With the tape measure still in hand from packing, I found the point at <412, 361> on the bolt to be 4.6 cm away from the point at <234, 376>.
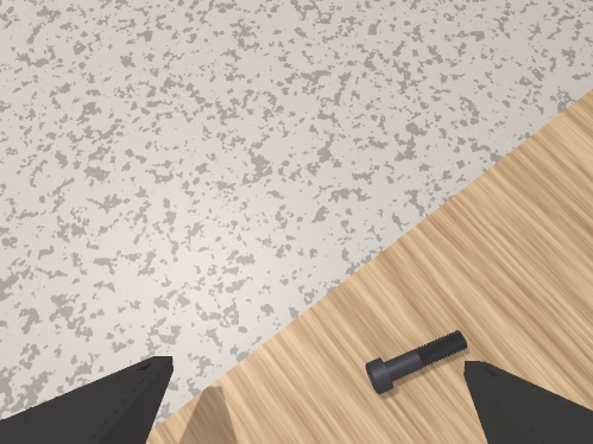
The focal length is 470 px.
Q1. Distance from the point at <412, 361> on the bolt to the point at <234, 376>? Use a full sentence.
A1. Between the point at <412, 361> on the bolt and the point at <234, 376>, the distance is 4.6 cm.

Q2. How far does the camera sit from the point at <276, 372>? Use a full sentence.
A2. Relative to the camera, the point at <276, 372> sits at a depth of 12.4 cm.

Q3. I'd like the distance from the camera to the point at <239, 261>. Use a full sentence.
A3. The distance between the lens and the point at <239, 261> is 13.5 cm.

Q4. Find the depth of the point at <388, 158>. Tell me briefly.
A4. The depth at the point at <388, 158> is 14.4 cm.

